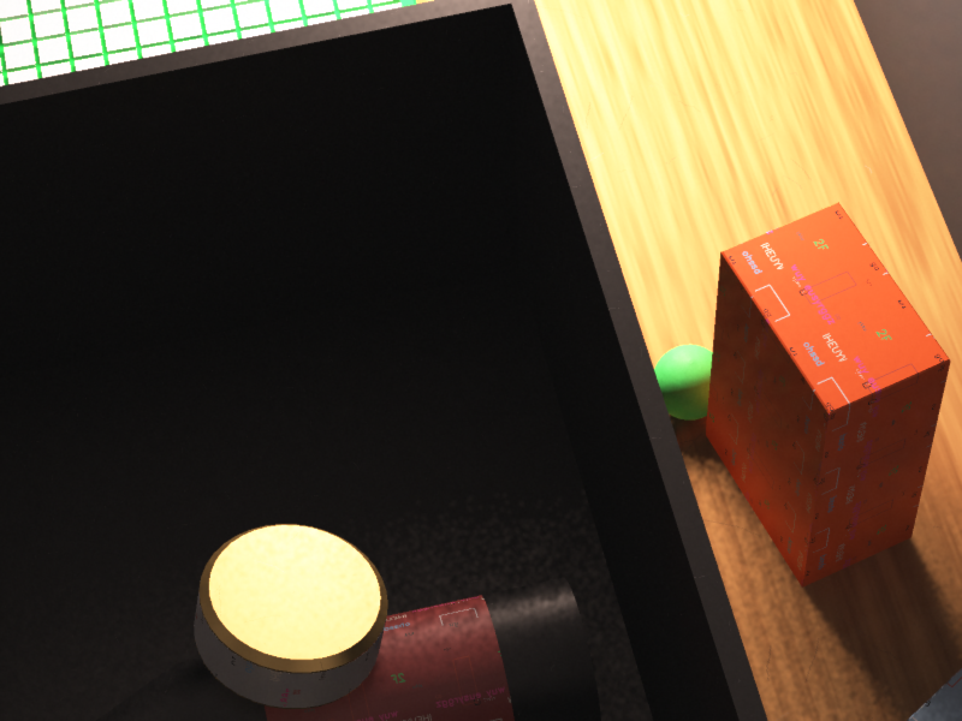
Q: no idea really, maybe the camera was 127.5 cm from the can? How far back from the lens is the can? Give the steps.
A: True span ≈ 8.3 cm
Opposite edges: (198, 603), (382, 630)
Apparent span = √((382 − 198)² + (630 − 603)²) = 186 px
Focal length ≈ 2640 px
Depth = focal length × true span ÷ apparent span = 2640 × 8.3 ÷ 186 = 117.8 cm
